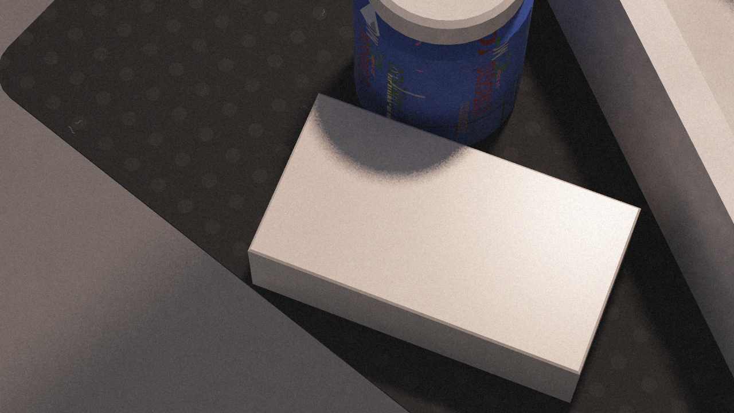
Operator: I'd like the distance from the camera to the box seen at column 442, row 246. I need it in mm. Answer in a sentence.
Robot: Measured from the camera, the box seen at column 442, row 246 is 668 mm away.
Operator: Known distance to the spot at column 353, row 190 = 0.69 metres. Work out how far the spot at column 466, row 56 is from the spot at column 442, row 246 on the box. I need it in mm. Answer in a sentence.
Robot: The distance from the spot at column 442, row 246 on the box to the spot at column 466, row 56 is 68 mm.
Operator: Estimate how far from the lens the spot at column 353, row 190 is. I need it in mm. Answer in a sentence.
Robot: Measured from the camera, the spot at column 353, row 190 is 690 mm away.
